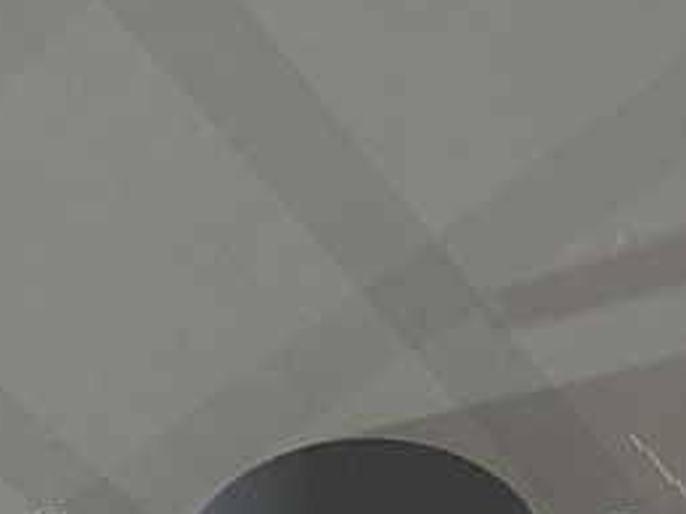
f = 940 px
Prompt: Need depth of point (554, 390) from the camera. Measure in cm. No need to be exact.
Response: around 13 cm

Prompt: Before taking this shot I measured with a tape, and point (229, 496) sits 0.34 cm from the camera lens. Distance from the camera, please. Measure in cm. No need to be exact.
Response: That 0.34 cm doesn't fit this picture. I'd estimate 13 cm.

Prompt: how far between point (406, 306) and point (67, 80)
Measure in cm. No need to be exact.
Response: around 5 cm

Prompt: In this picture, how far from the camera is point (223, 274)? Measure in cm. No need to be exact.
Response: around 12 cm

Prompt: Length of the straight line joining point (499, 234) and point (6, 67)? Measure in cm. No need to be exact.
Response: around 6 cm

